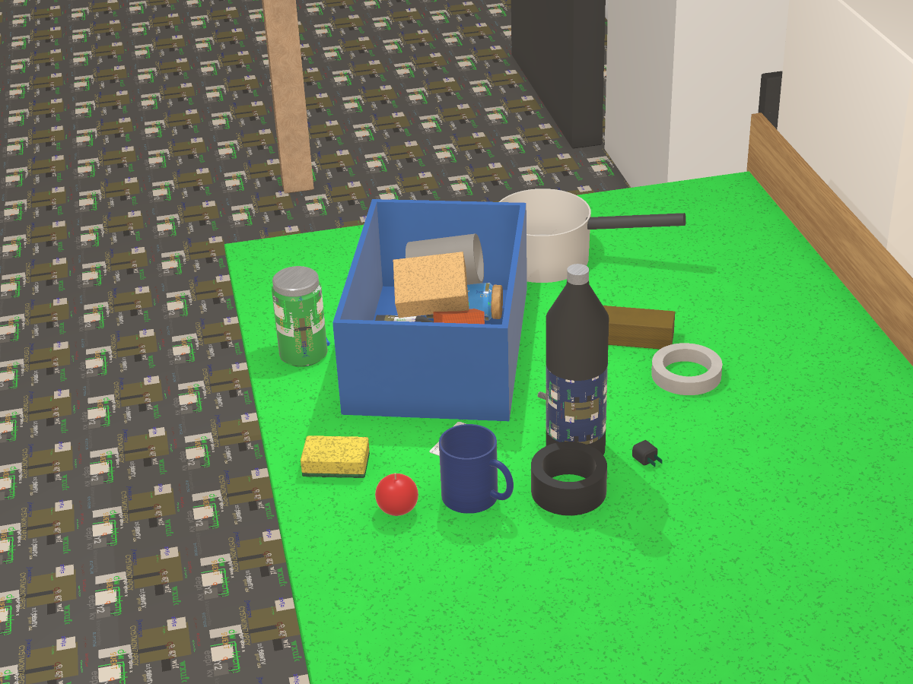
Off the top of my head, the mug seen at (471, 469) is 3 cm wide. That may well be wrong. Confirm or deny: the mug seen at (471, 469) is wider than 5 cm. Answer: yes
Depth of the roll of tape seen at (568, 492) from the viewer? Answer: 212 cm
